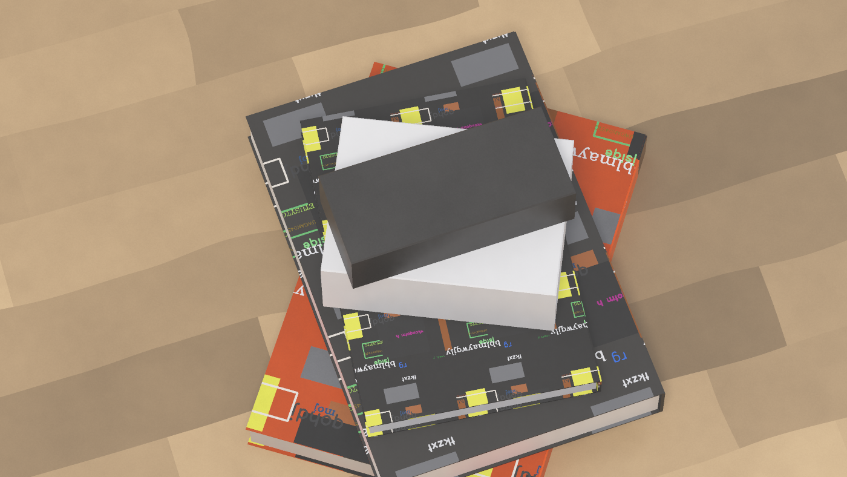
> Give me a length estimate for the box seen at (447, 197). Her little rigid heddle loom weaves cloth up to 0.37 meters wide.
0.13 meters
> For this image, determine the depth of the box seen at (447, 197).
2.06 meters
